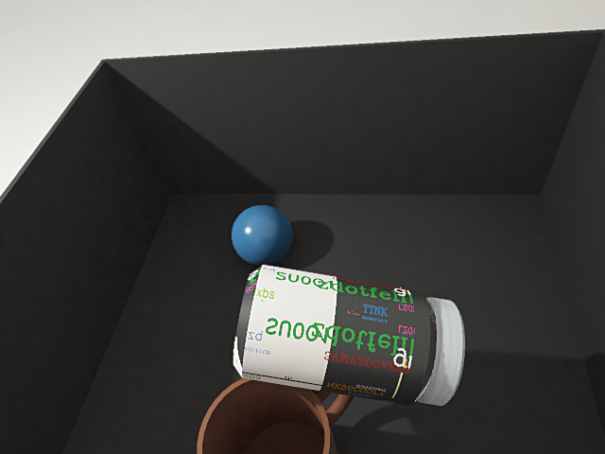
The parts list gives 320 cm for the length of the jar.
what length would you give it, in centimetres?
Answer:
About 11.7 cm, going by the photo. Is 320 cm a typo?
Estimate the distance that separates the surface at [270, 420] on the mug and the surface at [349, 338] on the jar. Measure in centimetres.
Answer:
My estimate is 13.8 cm.
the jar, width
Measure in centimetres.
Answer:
Somewhere near 6.1 cm.
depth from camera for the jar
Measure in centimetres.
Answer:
Maybe 23 cm.
